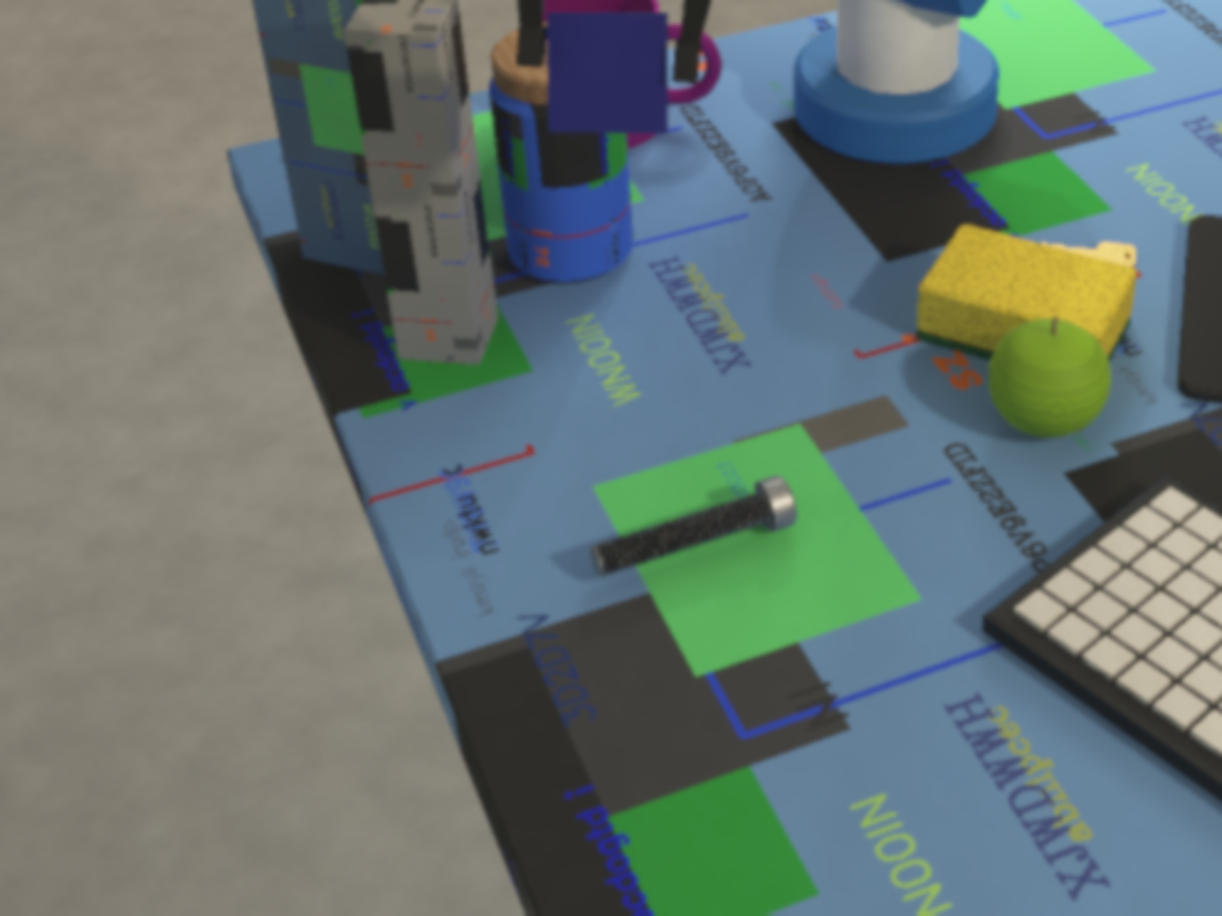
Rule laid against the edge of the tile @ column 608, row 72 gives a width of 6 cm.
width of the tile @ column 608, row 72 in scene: 6 cm
